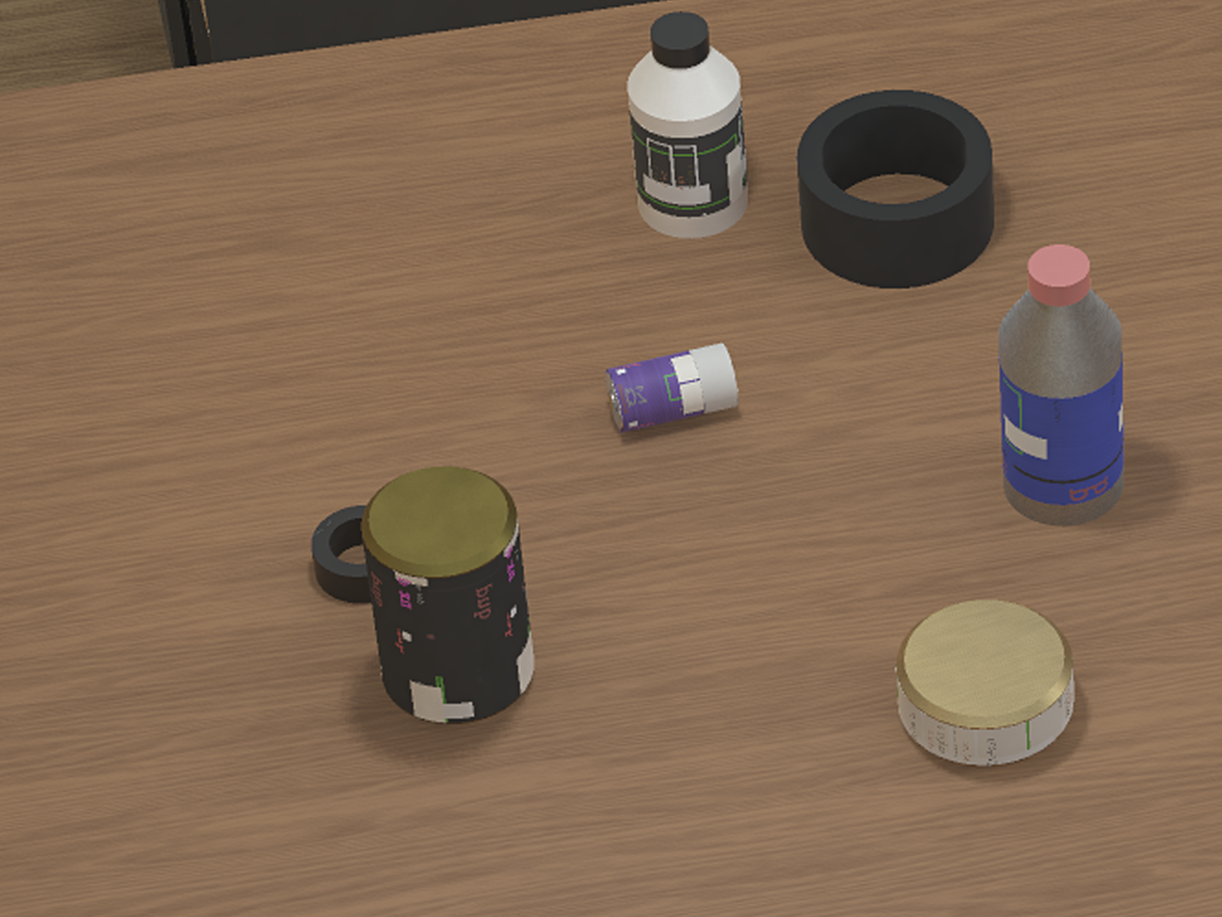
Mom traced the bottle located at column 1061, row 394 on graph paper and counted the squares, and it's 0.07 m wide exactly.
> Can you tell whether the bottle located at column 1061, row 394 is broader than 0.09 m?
No
